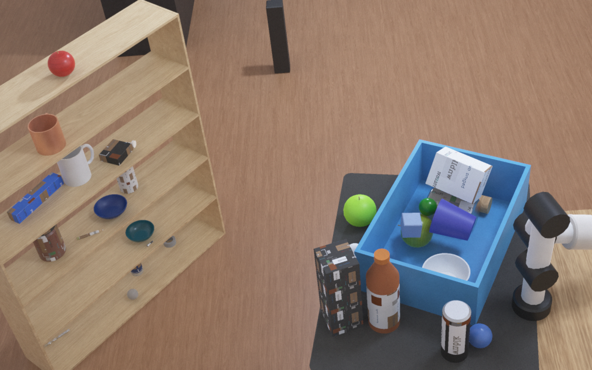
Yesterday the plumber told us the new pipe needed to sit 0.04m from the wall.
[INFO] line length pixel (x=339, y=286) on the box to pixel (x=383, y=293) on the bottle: 0.09m
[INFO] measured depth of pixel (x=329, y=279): 1.6m
